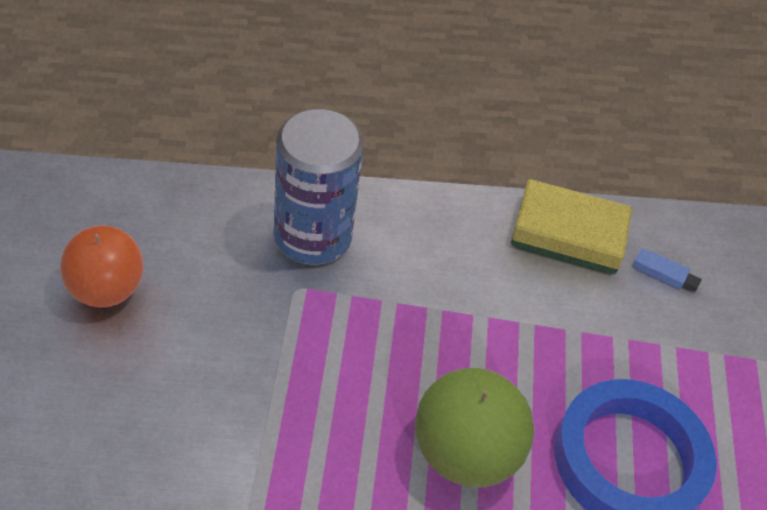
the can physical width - 0.062 metres.
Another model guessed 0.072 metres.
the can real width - 0.062 metres.
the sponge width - 0.06 metres.
